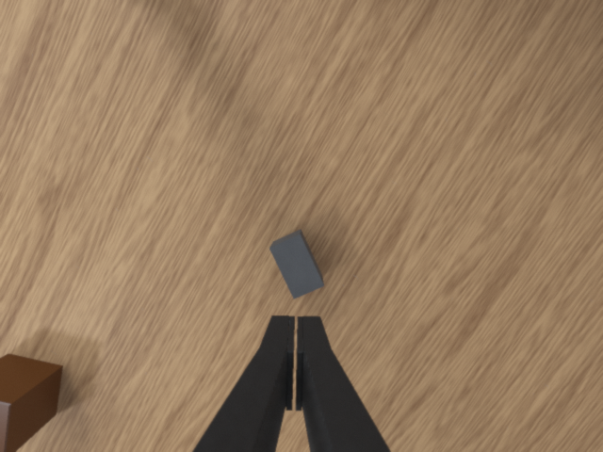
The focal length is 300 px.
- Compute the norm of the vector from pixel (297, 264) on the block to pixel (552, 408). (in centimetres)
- 29.4 centimetres
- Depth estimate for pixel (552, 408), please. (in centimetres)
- 29.8 centimetres
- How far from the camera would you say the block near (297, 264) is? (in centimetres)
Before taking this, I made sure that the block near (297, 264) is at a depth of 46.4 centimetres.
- 46.4 centimetres
